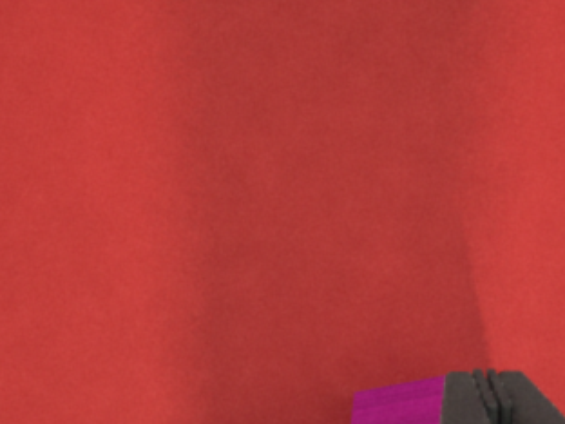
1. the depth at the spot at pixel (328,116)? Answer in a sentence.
The depth is 8 inches.
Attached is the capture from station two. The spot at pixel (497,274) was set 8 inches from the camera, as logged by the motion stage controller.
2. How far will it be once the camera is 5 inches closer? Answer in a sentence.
That comes to 3 inches.
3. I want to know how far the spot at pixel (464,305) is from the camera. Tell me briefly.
Depth: 8 inches.
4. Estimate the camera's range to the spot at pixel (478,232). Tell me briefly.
8 inches from the camera.
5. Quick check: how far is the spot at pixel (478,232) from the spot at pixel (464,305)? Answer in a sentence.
It comes to 1 inch.
